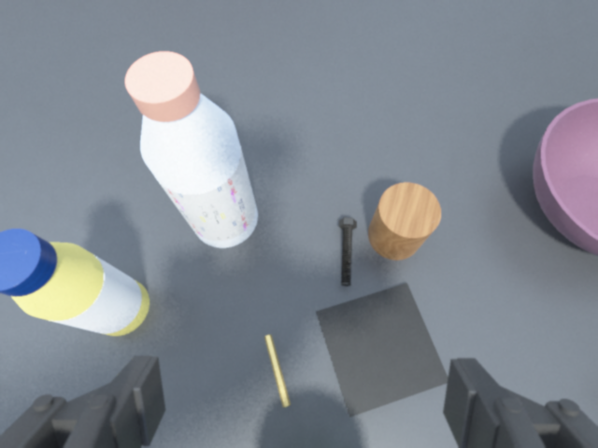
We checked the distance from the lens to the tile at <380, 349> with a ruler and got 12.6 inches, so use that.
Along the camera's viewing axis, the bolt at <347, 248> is 13.7 inches out.
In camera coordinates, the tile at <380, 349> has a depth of 12.6 inches.
